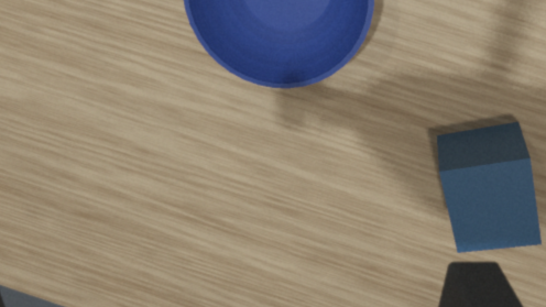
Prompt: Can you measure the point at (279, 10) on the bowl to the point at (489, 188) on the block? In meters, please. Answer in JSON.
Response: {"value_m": 0.159}

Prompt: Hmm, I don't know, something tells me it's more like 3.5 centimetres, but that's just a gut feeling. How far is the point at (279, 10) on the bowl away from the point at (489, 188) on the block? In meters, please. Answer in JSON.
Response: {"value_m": 0.159}

